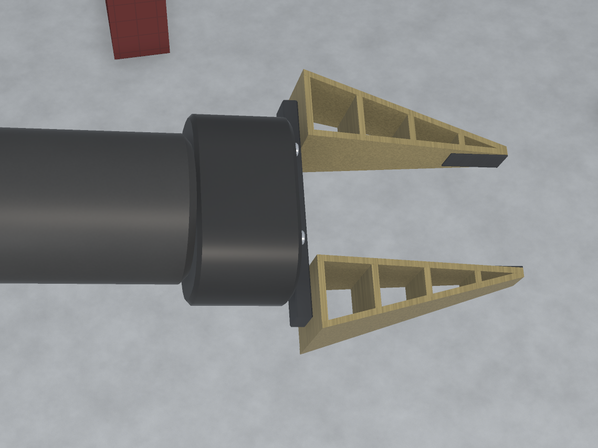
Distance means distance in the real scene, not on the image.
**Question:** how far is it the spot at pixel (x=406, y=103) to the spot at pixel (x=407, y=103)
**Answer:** 0.2 cm.

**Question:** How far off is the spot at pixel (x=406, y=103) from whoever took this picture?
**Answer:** 213.4 cm.

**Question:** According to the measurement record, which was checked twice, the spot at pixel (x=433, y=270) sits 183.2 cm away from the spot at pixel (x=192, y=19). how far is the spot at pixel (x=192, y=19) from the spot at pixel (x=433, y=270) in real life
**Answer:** 183.2 cm.

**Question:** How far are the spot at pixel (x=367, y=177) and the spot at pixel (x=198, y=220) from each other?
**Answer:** 156.7 cm.

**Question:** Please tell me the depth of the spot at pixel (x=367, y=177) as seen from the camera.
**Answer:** 197.1 cm.

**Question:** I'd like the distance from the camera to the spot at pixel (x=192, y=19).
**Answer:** 221.5 cm.

